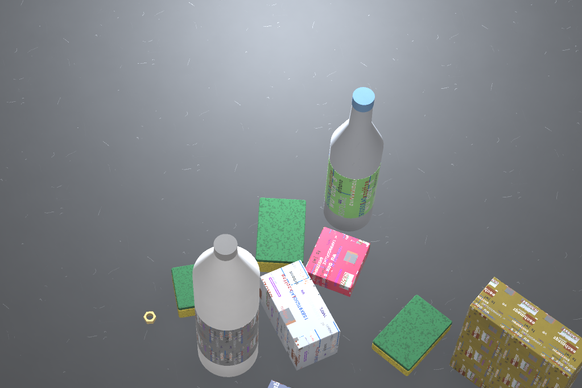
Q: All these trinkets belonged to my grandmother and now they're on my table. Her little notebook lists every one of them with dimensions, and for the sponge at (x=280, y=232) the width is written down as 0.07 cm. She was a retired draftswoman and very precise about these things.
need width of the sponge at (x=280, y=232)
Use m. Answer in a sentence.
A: It looks closer to 0.07 m, so I'd double-check that 0.07 cm.
